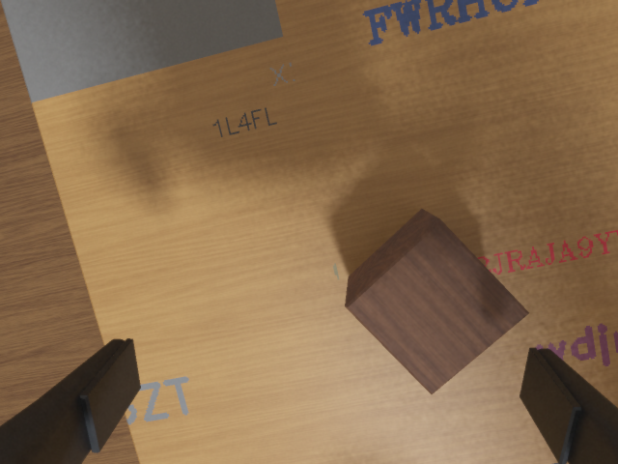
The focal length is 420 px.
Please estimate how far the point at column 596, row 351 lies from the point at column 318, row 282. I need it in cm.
Just about 11.7 centimeters.
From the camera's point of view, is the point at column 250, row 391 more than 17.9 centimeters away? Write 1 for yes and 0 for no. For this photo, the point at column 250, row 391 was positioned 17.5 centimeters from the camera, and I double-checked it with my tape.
0
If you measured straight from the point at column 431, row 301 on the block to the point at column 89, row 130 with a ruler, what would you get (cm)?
I get 14.3 centimeters.
